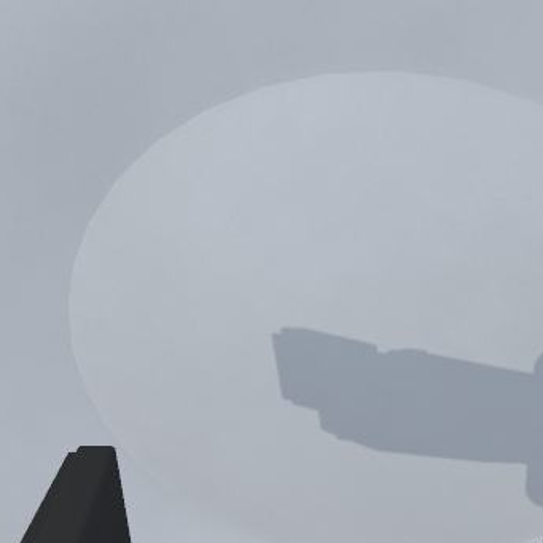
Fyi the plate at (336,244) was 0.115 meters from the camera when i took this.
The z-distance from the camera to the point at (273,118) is 0.105 meters.
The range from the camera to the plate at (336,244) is 0.115 meters.
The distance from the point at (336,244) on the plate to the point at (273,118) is 0.021 meters.
